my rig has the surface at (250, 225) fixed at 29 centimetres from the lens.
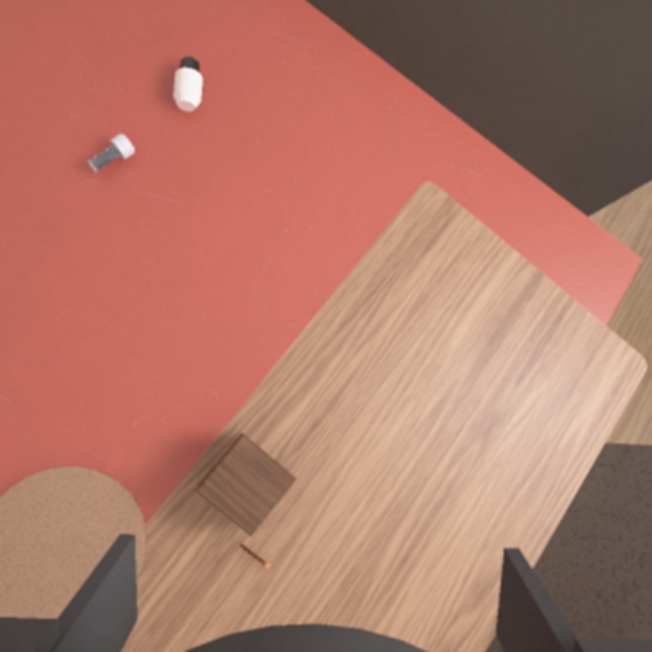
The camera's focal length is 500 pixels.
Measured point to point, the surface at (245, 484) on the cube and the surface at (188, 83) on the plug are 21.9 centimetres apart.
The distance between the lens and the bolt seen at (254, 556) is 25.4 centimetres.
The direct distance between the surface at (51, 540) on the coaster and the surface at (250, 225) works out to 19 centimetres.
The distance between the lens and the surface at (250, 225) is 29 centimetres.
